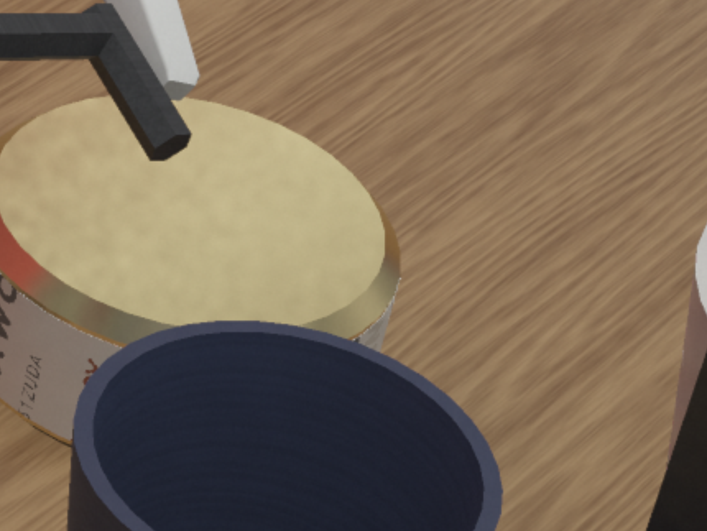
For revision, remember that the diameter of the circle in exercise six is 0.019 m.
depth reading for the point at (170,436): 0.592 m
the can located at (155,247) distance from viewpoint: 0.689 m
